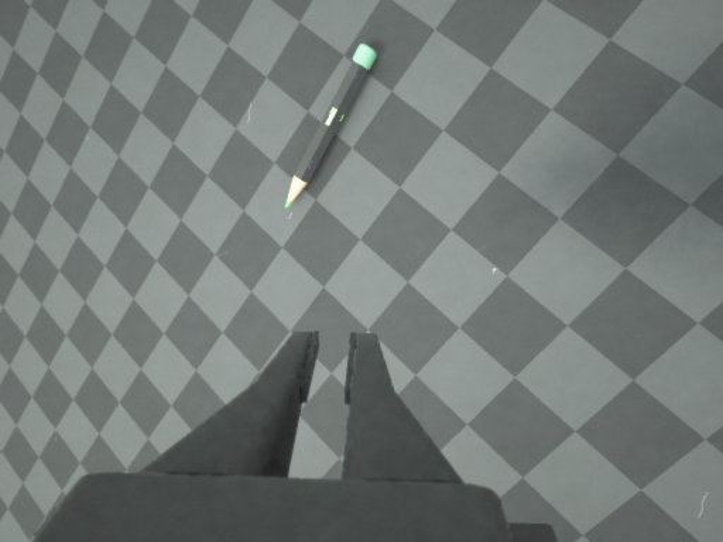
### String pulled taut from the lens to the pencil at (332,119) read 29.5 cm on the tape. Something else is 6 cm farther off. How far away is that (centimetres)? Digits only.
35.5

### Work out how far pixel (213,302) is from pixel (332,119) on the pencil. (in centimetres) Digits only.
17.7

